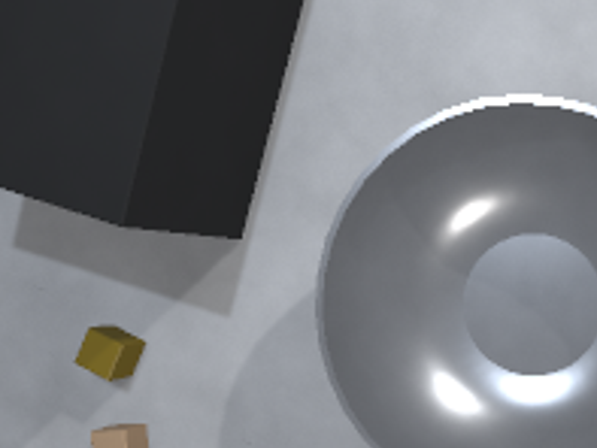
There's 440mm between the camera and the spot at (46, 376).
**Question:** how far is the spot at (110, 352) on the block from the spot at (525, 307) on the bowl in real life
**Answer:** 204mm.

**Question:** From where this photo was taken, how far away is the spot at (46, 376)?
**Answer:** 440mm.

